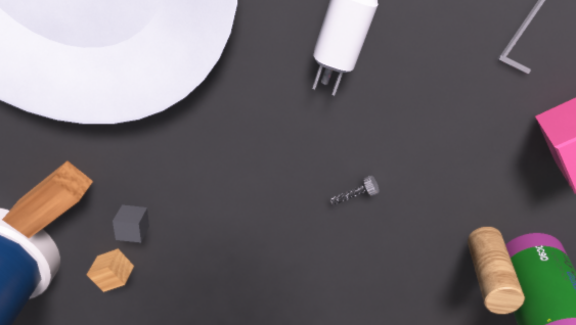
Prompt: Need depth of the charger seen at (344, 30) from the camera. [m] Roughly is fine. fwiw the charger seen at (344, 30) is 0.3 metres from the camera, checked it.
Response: In camera coordinates, the charger seen at (344, 30) has a depth of 0.3 metres.

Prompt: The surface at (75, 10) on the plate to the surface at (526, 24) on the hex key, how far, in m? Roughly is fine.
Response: In the real scene, the surface at (75, 10) on the plate and the surface at (526, 24) on the hex key are separated by 0.29 metres, point to point.

